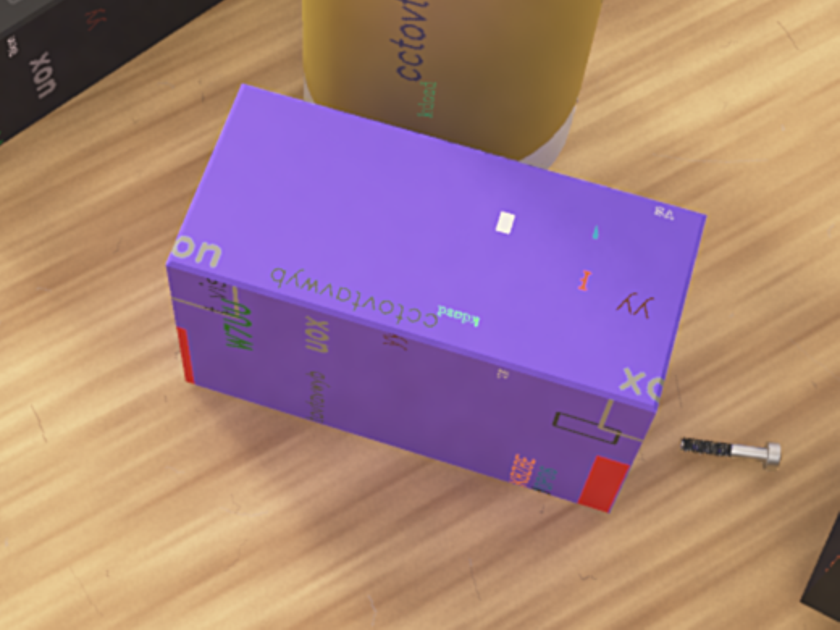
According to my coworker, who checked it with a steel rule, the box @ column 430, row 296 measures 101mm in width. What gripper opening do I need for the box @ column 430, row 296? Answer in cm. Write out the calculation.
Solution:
Real size ≈ 10.1 cm (your figure)
There's nothing to calculate: the width is 10.1 cm.
